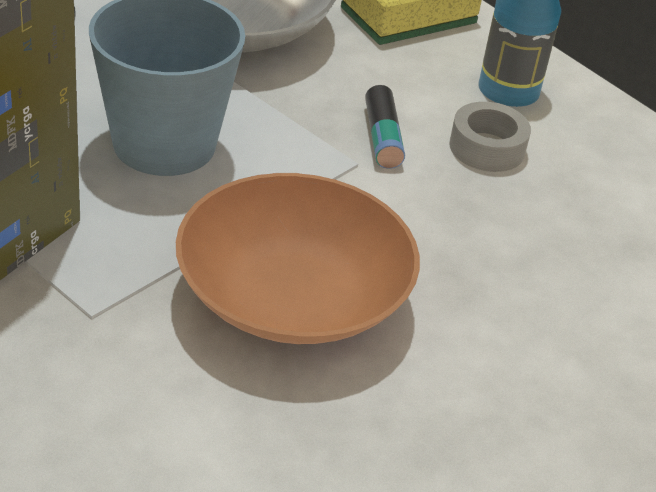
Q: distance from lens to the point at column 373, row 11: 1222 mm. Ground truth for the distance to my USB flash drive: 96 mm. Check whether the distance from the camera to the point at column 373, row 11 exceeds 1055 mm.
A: Yes
